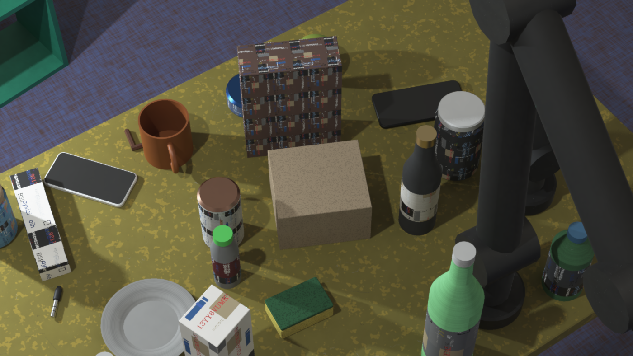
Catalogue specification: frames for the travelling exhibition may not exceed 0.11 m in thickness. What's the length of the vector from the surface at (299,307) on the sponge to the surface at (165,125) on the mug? Approx. 0.43 m.
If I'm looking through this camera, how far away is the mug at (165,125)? Approx. 2.11 m.
